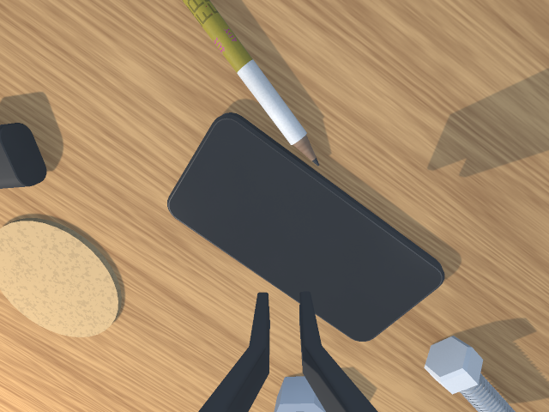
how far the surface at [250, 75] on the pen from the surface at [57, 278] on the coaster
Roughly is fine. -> approx 19 cm
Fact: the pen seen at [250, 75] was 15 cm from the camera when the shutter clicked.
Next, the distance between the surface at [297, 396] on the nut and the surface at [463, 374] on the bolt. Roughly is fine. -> 10 cm
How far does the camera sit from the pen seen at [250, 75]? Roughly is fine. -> 15 cm, as you mentioned.
